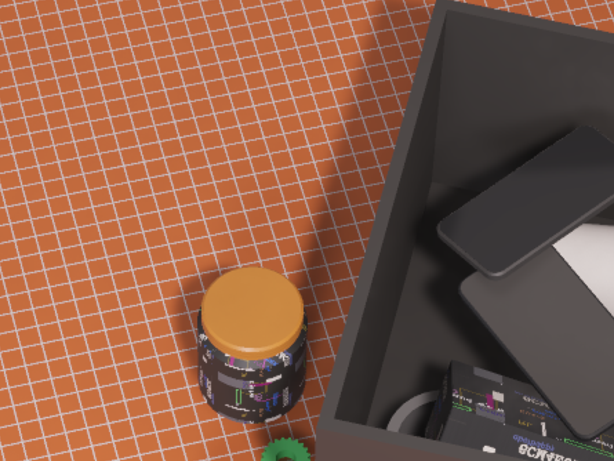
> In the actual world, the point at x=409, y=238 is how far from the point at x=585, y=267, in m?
That's roughly 0.14 metres.
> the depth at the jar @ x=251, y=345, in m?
It's about 2.24 metres away.
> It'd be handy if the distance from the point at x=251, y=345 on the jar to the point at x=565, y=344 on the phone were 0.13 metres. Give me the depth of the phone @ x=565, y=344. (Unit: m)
Estimated at 2.19 metres.
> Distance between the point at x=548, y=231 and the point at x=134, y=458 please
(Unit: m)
Roughly 0.35 metres in a straight line.
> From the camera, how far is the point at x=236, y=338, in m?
It's 2.24 metres away.
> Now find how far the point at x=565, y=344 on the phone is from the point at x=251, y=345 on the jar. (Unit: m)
Roughly 0.23 metres.
